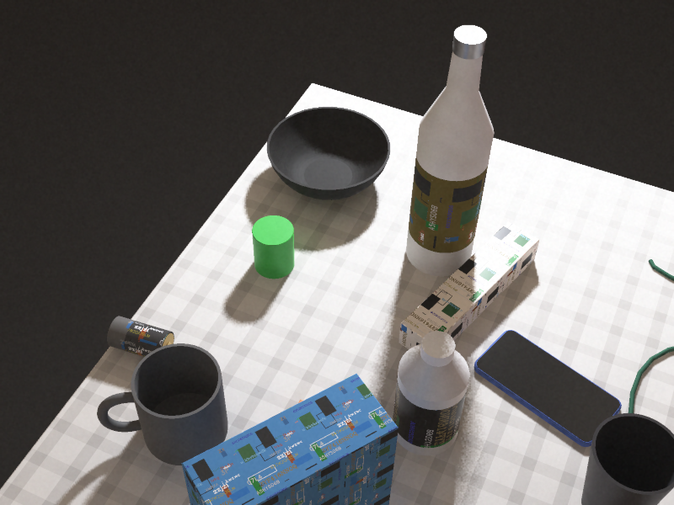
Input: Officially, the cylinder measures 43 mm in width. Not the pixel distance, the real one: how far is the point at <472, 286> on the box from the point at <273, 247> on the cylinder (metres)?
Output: 0.217
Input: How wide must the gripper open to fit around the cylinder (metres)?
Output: 0.043
